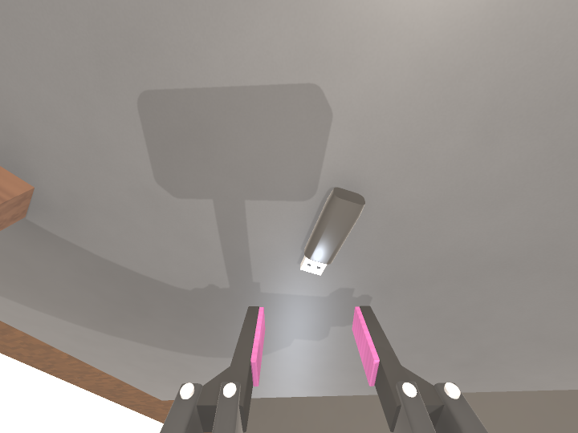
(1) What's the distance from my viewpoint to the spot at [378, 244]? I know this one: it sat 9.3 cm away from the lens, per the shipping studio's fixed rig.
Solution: The distance between the lens and the spot at [378, 244] is 9.3 cm.
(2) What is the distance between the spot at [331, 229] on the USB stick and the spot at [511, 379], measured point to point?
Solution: The 3D distance between the spot at [331, 229] on the USB stick and the spot at [511, 379] comes to 17 cm.
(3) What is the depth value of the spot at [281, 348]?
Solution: Measured from the camera, the spot at [281, 348] is 15.9 cm away.
